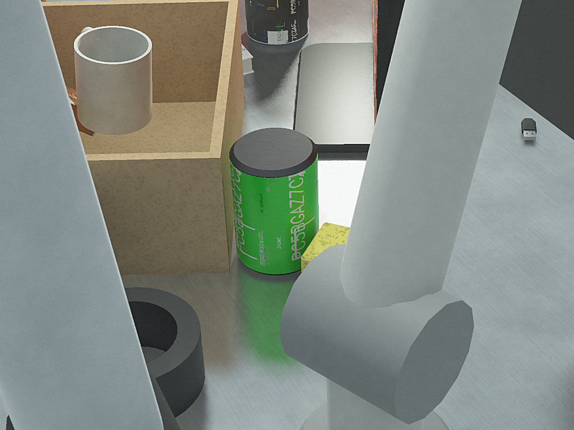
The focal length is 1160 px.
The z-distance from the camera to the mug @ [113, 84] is 42 inches.
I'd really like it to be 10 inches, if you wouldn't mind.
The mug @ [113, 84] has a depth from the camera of 42 inches.
